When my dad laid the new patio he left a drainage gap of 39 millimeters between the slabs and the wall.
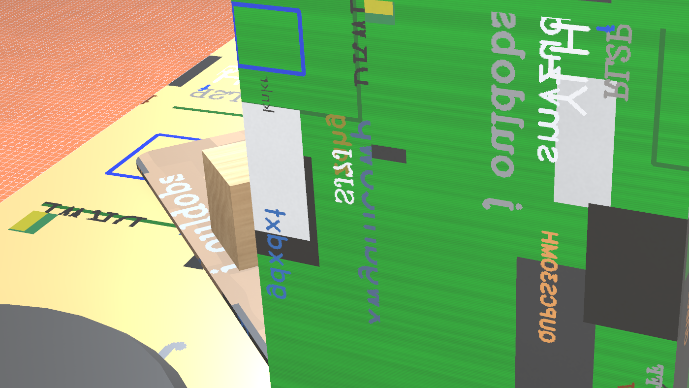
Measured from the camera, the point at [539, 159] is 232 millimeters away.
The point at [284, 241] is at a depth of 272 millimeters.
